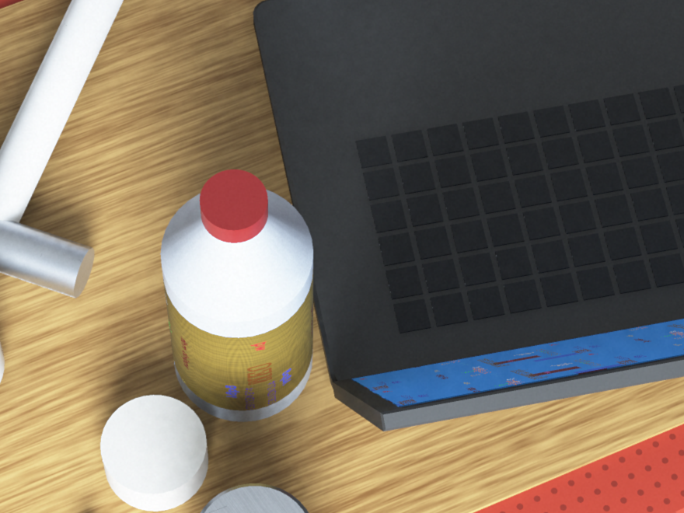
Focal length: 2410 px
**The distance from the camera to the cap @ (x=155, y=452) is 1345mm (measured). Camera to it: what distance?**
1345mm

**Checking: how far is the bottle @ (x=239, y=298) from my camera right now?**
1248mm

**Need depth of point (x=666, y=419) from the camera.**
1388mm

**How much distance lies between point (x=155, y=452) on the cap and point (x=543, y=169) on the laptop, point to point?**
293mm

